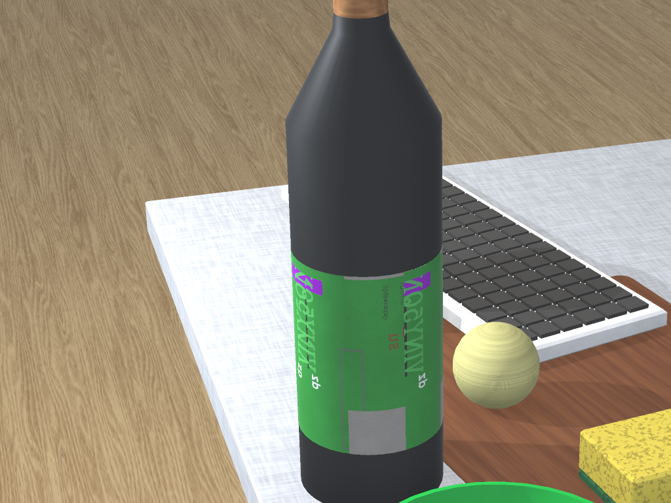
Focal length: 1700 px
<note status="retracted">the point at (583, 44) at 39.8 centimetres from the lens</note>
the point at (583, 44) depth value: 445.9 centimetres.
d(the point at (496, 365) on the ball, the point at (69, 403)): 179.6 centimetres.
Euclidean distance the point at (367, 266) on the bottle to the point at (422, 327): 5.7 centimetres.
